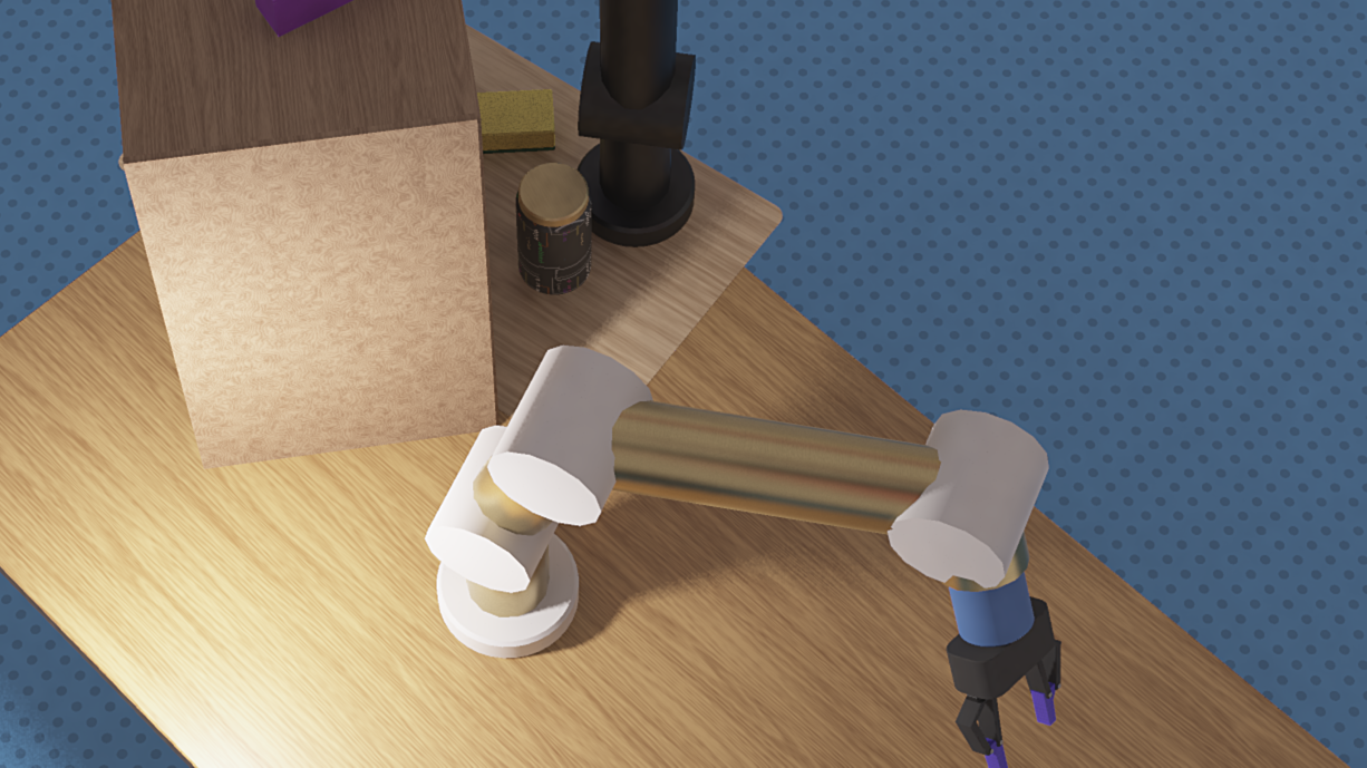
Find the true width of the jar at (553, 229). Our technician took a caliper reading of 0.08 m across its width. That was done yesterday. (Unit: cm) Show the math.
Physical size = 8.0 cm, as given
No estimate is needed, so the answer is 8.0 cm.
